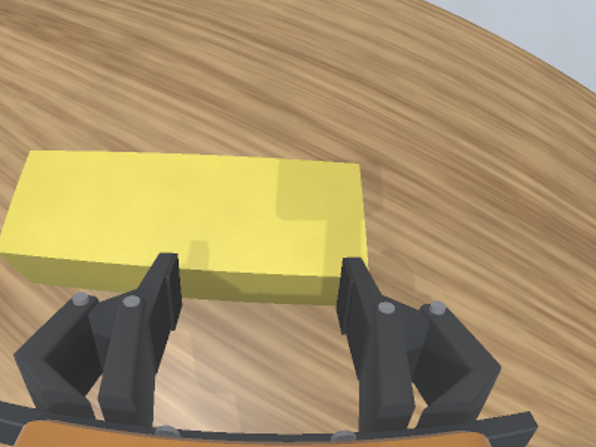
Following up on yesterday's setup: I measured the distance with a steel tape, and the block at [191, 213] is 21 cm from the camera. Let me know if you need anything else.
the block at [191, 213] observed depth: 21 cm
